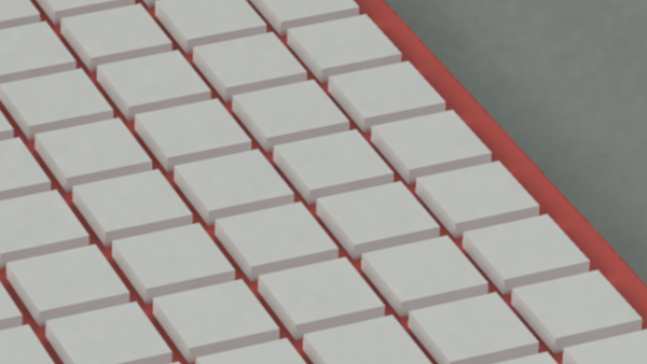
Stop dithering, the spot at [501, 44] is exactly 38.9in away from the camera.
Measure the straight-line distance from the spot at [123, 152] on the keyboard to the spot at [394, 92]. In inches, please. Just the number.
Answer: 2.7
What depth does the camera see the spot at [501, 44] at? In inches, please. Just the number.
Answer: 38.9
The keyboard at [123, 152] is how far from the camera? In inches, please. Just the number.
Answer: 35.3
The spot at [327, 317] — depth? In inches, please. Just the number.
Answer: 33.1
